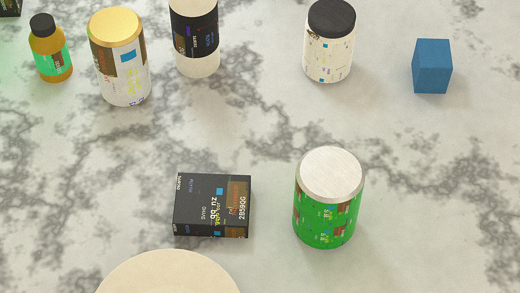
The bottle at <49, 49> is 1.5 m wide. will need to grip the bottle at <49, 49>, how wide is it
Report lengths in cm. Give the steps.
1.5 m can't be right, so I'll go by the picture.
Depth ≈ 104.6 cm
Edge pixels: (32, 53), (66, 42)
Apparent size = √((66 − 32)² + (53 − 42)²) = 36 px
Focal length ≈ 830 px
Physical size = depth × apparent size / focal length = 104.6 × 36 / 830 = 4.5 cm
